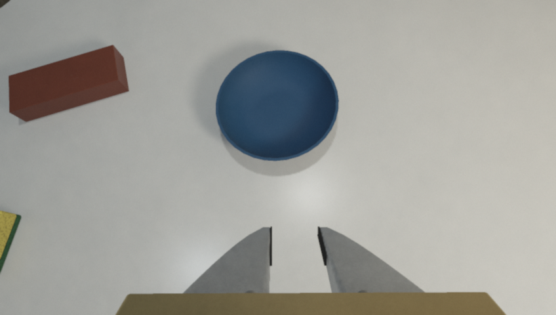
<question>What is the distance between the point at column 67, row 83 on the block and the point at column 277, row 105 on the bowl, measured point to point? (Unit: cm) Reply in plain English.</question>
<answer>The distance from the point at column 67, row 83 on the block to the point at column 277, row 105 on the bowl is 24.4 cm.</answer>
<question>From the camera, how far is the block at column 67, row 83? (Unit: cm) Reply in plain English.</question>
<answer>The block at column 67, row 83 has a depth from the camera of 41.4 cm.</answer>
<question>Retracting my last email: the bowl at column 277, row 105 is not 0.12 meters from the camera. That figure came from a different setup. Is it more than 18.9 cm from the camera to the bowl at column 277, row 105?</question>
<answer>Yes</answer>
